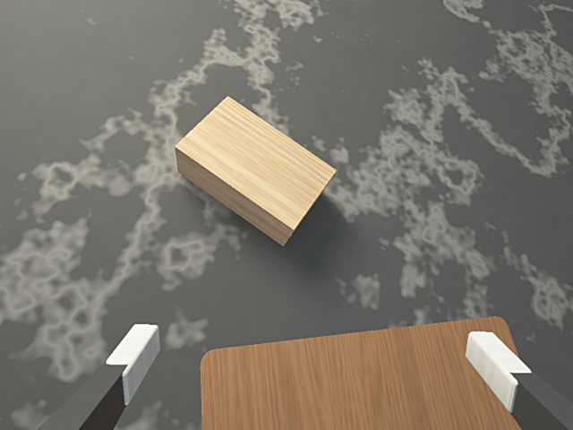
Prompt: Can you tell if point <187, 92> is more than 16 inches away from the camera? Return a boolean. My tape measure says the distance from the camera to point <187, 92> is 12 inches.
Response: false

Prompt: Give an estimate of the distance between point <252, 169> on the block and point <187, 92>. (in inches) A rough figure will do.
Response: The vector from point <252, 169> on the block to point <187, 92> has a length of 4 inches.

